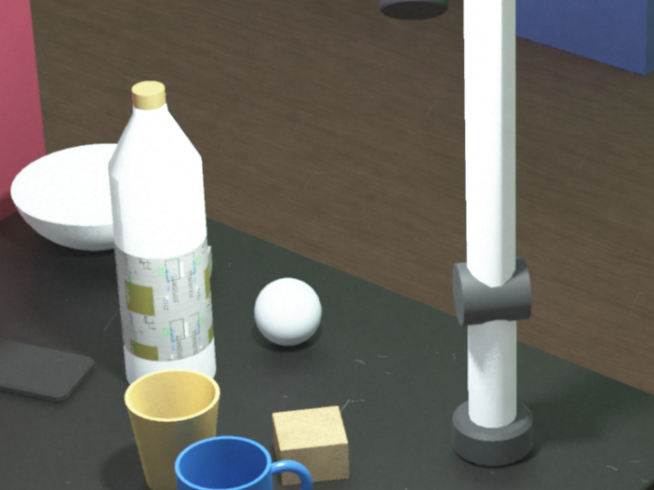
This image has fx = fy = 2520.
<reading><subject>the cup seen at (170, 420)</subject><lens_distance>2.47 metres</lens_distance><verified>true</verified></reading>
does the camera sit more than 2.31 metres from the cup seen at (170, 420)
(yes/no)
Yes.

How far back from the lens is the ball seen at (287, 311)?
2.72 metres.

